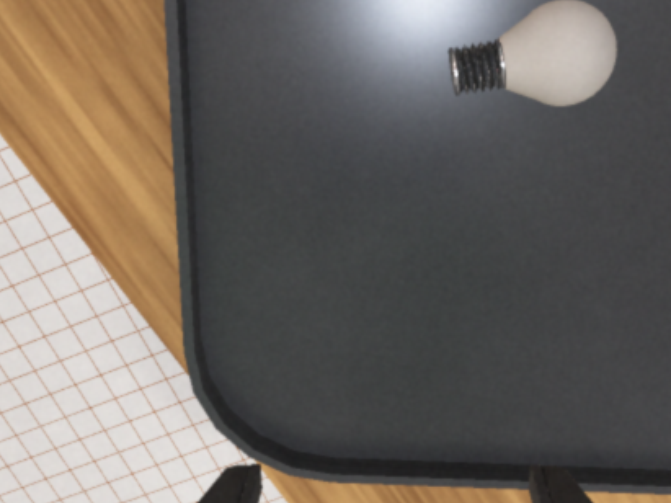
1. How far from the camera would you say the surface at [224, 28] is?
7.3 in
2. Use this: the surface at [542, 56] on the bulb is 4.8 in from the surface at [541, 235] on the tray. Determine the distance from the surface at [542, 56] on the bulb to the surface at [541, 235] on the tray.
4.8 in
